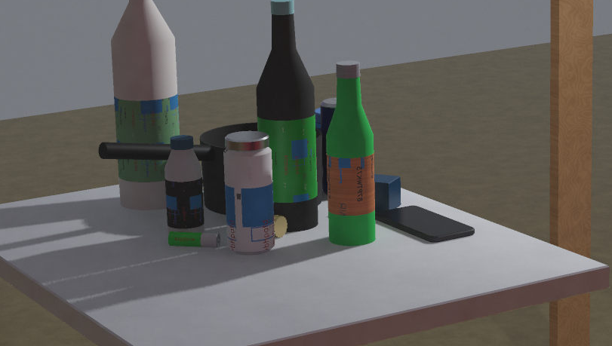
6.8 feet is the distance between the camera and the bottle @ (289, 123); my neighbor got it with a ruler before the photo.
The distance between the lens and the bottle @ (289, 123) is 6.8 feet.
